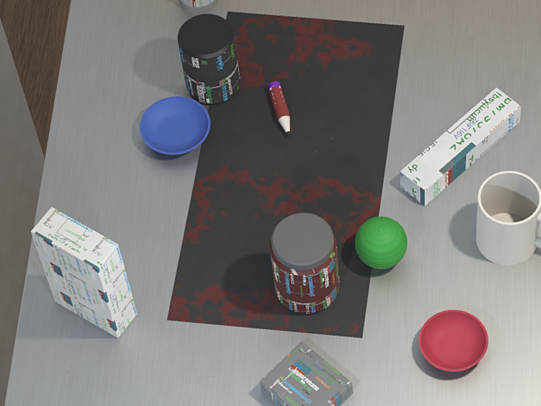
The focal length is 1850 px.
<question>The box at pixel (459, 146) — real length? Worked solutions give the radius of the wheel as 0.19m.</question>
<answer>0.19m.</answer>
